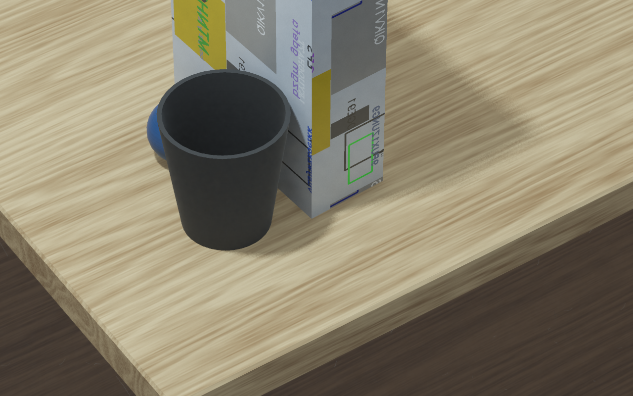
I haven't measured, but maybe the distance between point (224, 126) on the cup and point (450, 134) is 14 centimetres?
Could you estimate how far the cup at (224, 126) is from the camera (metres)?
1.72 m
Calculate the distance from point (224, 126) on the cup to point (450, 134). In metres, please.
0.16 m
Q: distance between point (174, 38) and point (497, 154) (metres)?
0.22 m
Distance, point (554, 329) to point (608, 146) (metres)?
1.08 m
